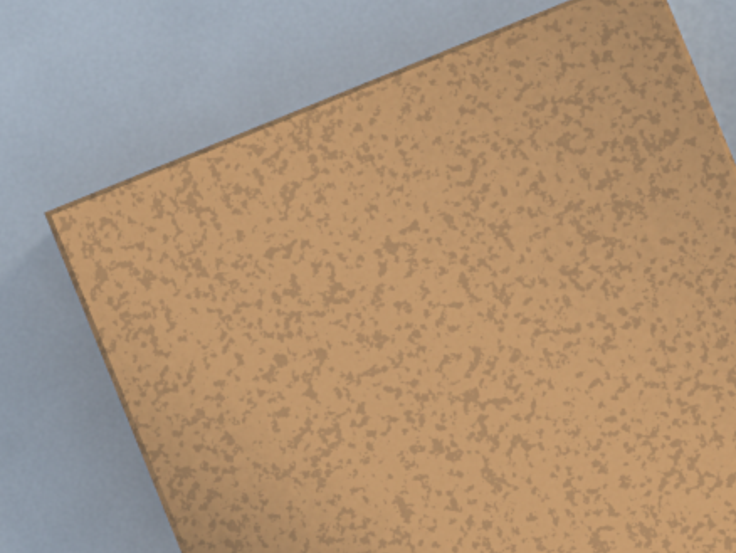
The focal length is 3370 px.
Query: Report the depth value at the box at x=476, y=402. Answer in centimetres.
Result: 45.3 centimeters.
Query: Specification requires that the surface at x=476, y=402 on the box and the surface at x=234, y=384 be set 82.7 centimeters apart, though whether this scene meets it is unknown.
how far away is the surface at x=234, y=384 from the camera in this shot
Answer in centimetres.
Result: 45.2 centimeters.
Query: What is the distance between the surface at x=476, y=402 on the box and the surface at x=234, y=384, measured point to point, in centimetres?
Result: 3.3 centimeters.
